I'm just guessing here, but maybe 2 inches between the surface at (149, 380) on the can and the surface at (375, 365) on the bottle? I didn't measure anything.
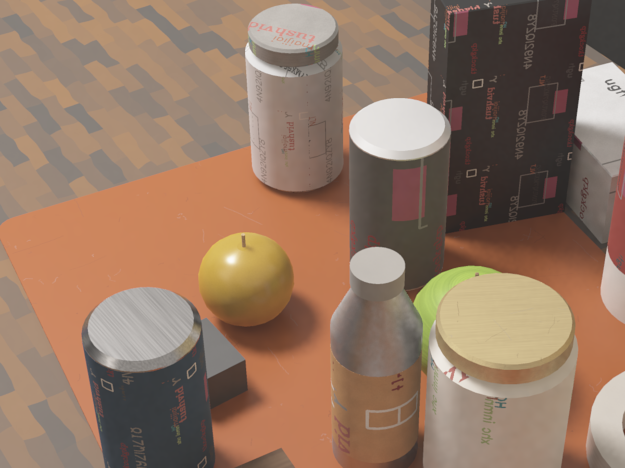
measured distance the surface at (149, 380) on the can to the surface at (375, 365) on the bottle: 5 inches
